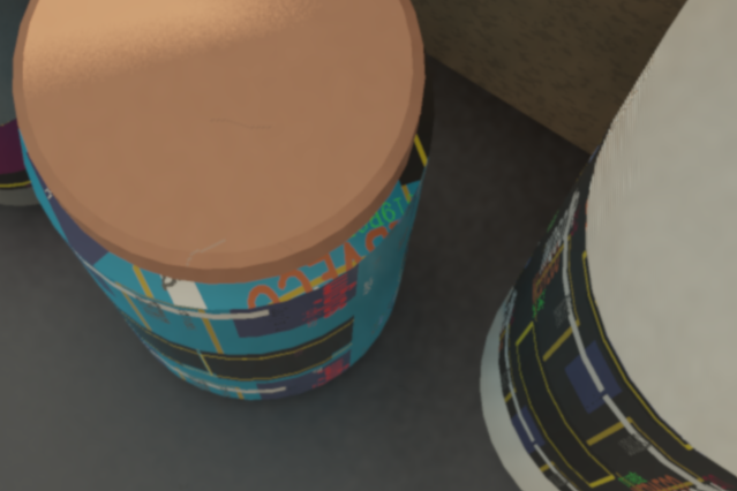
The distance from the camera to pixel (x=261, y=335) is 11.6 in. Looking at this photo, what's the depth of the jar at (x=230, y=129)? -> 9.8 in
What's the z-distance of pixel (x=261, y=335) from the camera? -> 11.6 in
